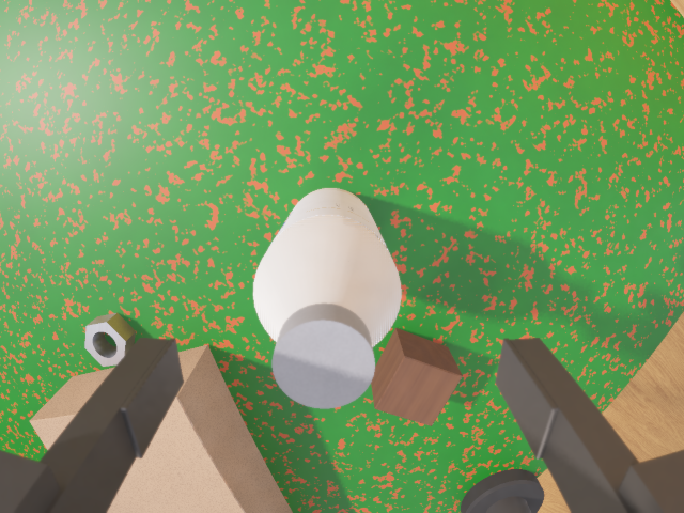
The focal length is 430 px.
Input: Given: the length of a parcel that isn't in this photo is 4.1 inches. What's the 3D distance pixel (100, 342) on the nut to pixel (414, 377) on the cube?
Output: about 10.2 inches
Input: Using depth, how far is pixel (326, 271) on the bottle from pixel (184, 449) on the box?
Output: about 8.1 inches
